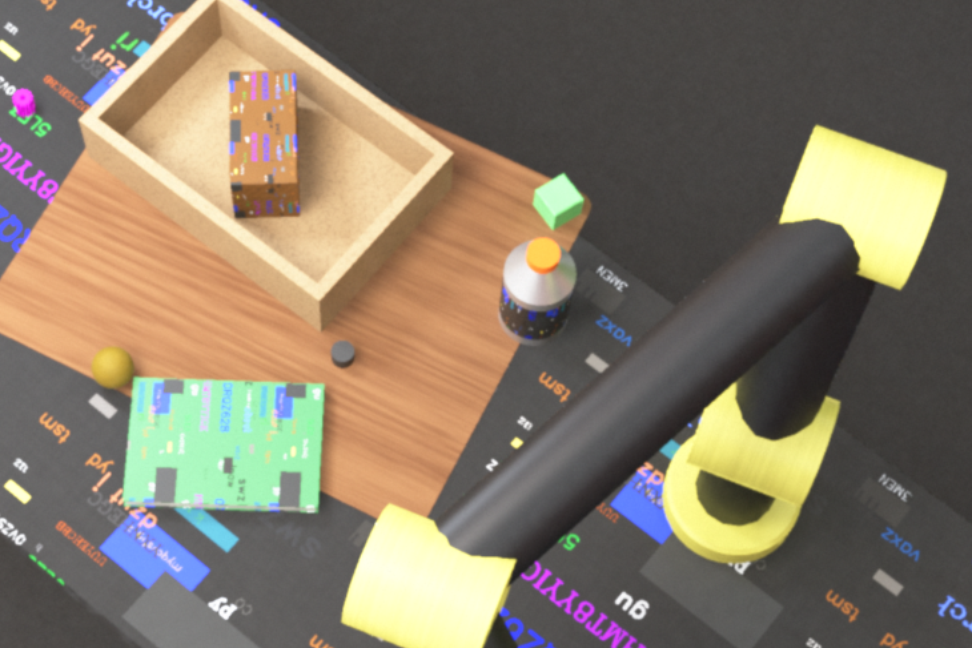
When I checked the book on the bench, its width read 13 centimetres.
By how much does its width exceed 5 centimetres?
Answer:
8 centimetres
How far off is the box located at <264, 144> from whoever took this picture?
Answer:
approximately 208 centimetres
